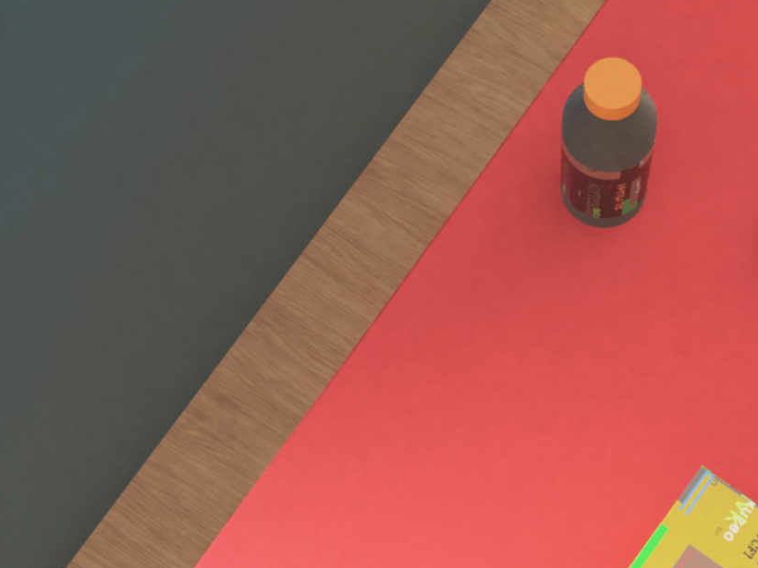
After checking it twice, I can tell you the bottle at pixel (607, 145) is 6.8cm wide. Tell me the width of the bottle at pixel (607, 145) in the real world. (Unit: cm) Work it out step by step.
True size = 6.8 cm (given)
No estimate is needed, so the answer is 6.8 cm.
